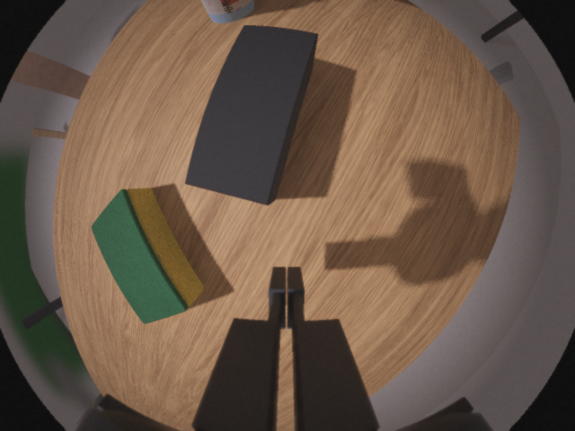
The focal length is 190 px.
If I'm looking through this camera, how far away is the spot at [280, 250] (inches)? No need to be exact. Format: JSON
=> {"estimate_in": 6}
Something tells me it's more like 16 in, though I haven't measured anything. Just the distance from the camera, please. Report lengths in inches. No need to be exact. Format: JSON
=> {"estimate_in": 6}
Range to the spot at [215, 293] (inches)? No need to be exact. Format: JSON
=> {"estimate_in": 6}
